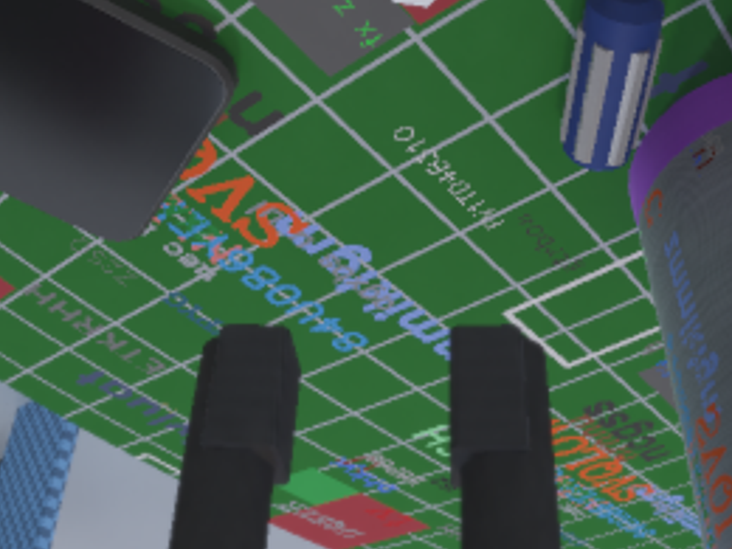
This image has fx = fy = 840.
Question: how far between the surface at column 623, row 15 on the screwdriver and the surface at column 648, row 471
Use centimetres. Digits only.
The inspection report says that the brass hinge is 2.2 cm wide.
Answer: 24.6

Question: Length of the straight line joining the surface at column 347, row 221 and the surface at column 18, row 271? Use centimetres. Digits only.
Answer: 11.1

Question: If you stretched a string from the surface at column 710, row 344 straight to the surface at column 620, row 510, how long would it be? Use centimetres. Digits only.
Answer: 25

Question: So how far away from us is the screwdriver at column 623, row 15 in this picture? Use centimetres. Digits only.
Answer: 15.4

